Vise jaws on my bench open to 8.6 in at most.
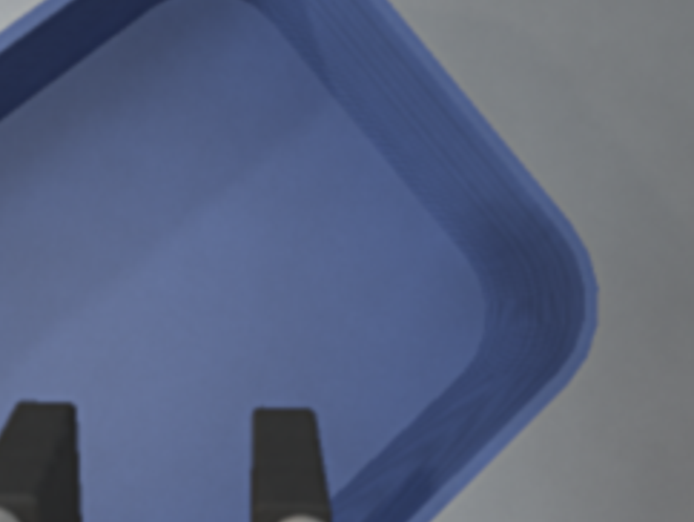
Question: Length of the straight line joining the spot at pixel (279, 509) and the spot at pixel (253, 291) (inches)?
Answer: Around 4.4 in.

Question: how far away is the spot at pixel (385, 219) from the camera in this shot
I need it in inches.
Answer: 8.7 in.

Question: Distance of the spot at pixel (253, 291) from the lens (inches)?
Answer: I'd say 8.2 in.

